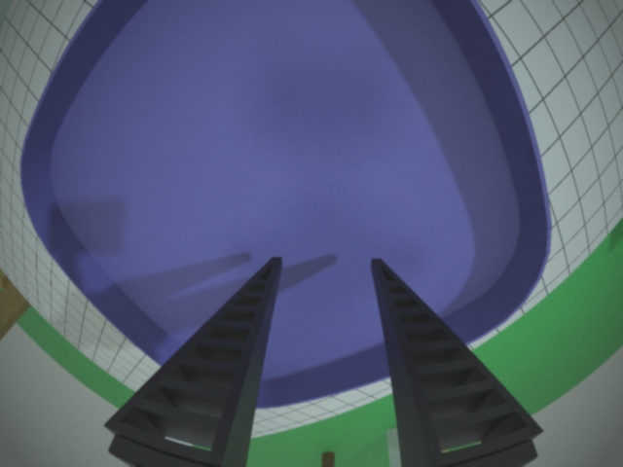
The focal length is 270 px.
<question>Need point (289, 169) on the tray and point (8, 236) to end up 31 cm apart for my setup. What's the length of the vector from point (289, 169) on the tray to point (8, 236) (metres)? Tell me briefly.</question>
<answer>It's about 0.35 m.</answer>
